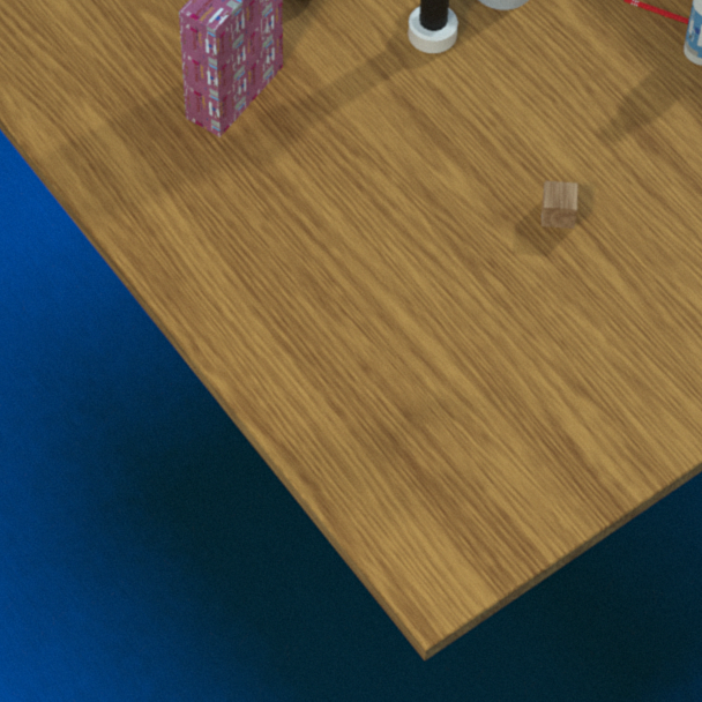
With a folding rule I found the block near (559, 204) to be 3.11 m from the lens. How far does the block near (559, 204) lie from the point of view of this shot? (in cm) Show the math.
Distance from the camera = 311.0 cm (your figure)
So the depth is 311.0 cm.
